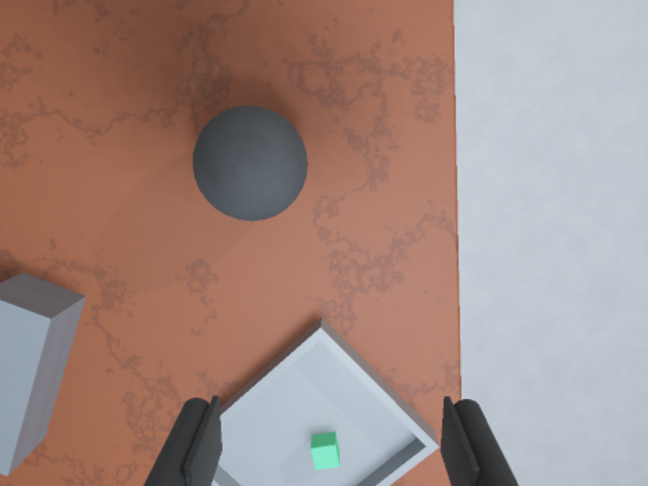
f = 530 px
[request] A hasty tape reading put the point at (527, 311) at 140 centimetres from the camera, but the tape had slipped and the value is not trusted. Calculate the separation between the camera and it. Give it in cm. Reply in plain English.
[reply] In camera coordinates, the point at (527, 311) has a depth of 112.1 centimetres.
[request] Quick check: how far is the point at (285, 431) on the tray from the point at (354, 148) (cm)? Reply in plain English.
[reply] Straight-line distance, the point at (285, 431) on the tray to the point at (354, 148): 20.8 centimetres.
